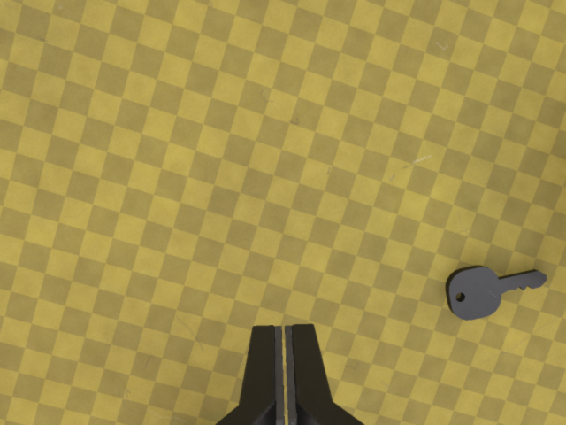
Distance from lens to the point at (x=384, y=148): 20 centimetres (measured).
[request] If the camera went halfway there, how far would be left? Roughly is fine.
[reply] 10 centimetres
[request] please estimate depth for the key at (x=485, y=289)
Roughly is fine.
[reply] 21 centimetres
